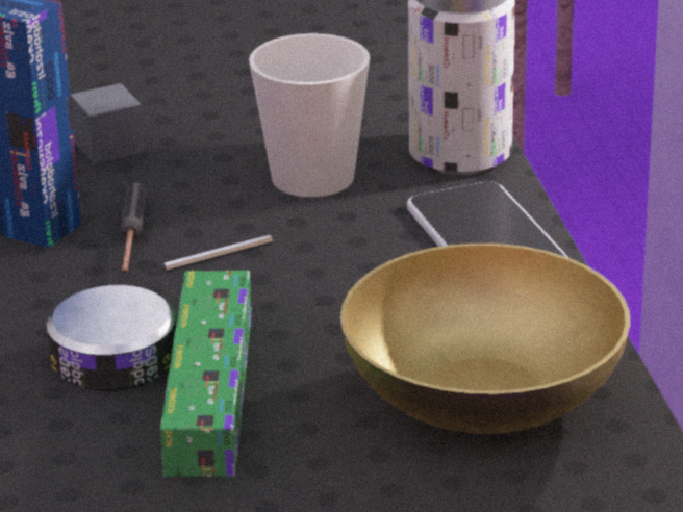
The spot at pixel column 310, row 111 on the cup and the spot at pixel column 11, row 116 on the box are 0.22 meters apart.
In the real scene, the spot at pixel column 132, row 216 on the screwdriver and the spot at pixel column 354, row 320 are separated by 0.26 meters, point to point.
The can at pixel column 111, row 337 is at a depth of 1.45 meters.
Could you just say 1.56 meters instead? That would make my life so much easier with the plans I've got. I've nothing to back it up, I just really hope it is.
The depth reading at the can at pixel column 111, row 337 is 1.45 meters.
